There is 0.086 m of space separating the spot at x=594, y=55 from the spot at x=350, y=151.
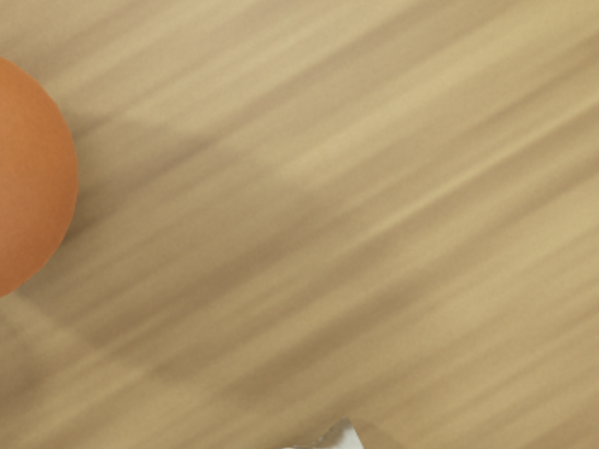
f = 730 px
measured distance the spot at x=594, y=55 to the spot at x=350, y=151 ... 0.086 m
